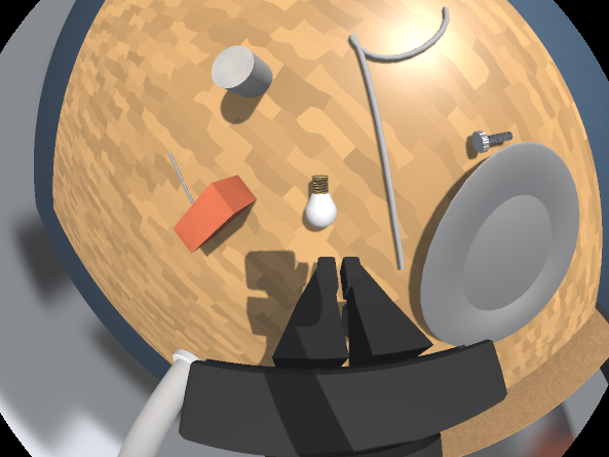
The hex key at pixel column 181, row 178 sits 208 mm from the camera.
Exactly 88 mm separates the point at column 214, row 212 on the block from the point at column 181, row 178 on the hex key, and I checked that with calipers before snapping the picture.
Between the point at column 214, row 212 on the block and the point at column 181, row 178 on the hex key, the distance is 88 mm.
